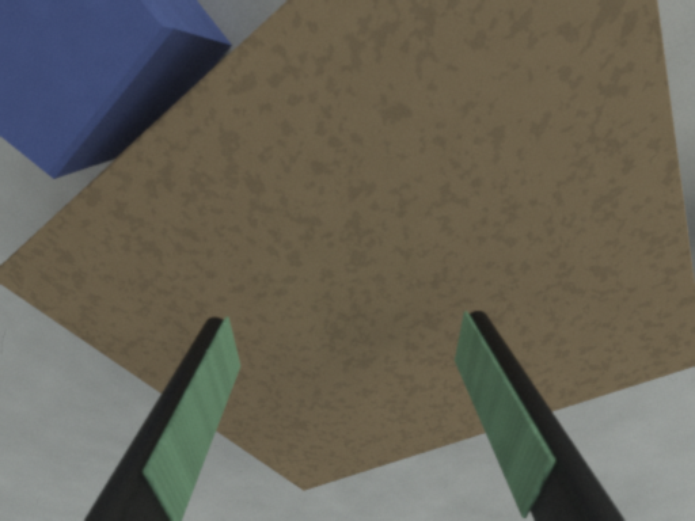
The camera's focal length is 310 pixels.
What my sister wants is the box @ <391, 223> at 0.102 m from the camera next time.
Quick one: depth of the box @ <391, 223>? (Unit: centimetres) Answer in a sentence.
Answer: The box @ <391, 223> is at a depth of 9.9 cm.
